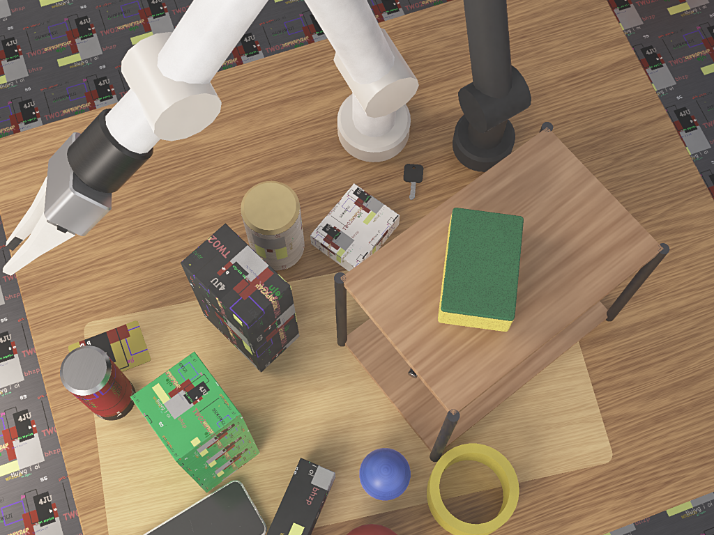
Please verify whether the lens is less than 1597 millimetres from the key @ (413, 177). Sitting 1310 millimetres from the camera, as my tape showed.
yes

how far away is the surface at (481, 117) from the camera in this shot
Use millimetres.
1191

